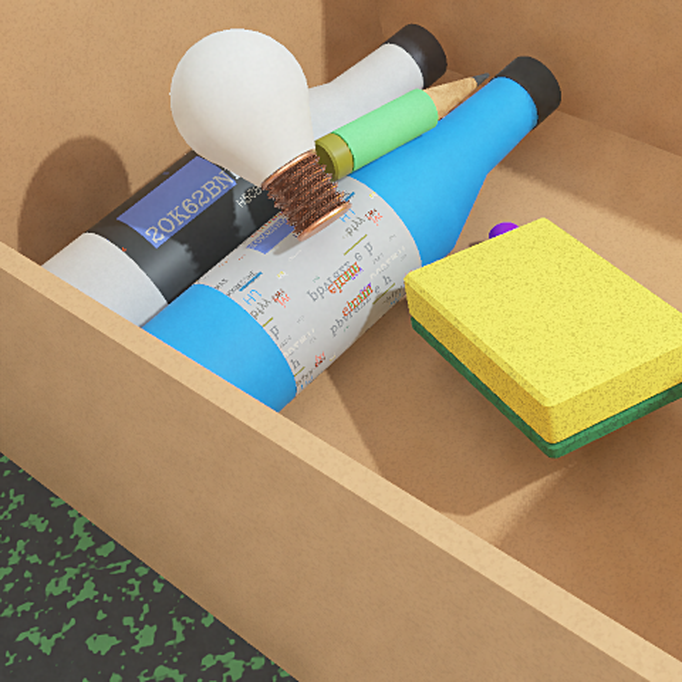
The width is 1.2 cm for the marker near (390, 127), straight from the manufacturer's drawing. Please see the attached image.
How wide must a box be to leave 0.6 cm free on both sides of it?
2.4 cm
